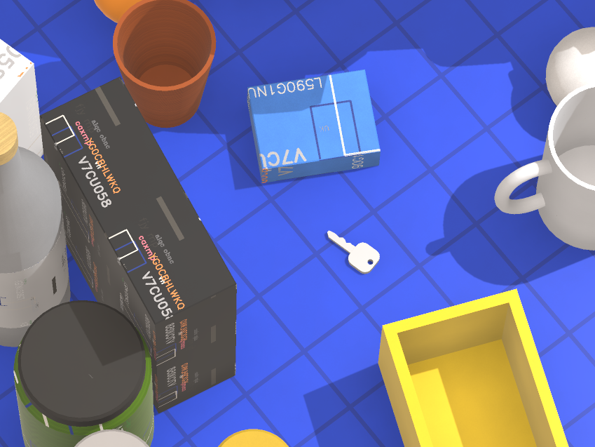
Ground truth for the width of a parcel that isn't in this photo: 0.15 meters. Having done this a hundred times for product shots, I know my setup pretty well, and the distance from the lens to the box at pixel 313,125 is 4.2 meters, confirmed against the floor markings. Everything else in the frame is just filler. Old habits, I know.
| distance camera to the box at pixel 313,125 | 4.2 meters |
